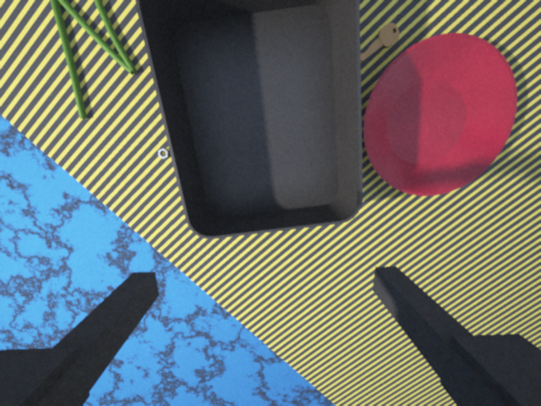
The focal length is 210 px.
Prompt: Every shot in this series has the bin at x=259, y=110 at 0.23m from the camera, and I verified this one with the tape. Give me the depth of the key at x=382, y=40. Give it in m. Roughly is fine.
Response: 0.22

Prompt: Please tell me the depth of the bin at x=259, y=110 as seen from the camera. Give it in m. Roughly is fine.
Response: 0.23

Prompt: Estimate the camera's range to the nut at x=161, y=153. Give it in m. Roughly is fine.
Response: 0.24

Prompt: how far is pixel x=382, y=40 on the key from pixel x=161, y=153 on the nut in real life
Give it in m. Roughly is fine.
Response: 0.27

